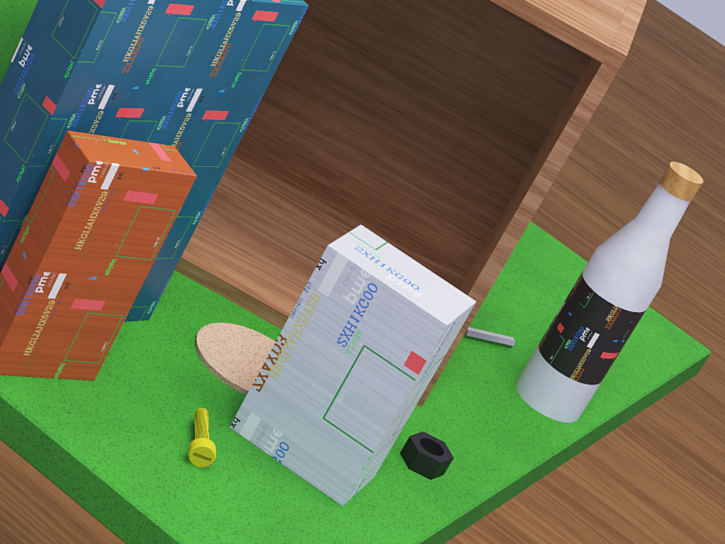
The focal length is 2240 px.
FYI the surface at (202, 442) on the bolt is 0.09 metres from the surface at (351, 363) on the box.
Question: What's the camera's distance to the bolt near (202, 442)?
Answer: 1.18 metres

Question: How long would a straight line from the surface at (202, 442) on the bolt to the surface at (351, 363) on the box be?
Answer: 0.09 metres

